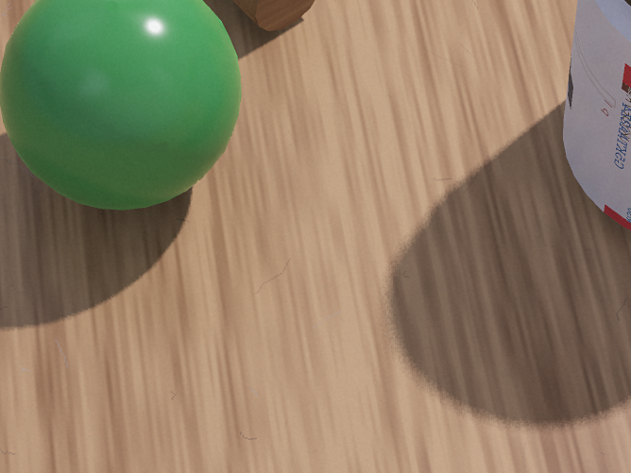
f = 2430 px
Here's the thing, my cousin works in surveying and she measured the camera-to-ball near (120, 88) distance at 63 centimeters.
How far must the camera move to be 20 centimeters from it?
43 centimeters
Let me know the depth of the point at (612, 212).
roughly 67 centimeters
